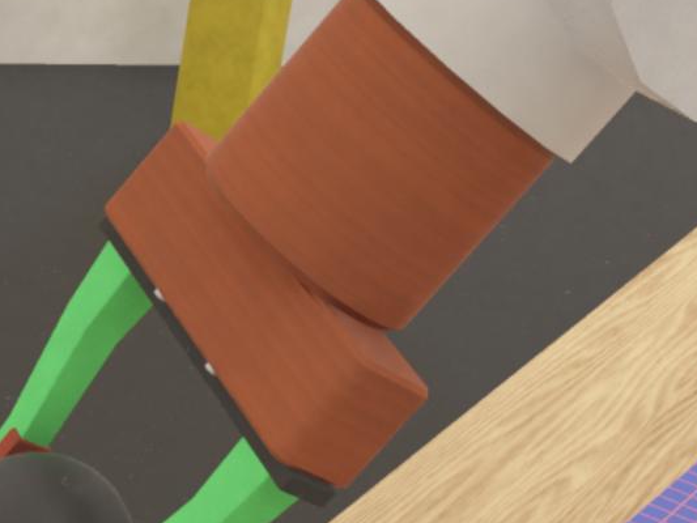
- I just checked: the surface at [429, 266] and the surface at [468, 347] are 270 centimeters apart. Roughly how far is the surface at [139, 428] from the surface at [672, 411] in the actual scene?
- The surface at [139, 428] and the surface at [672, 411] are 173 centimeters apart.
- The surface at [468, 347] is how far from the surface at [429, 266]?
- Between the surface at [429, 266] and the surface at [468, 347], the distance is 270 centimeters.
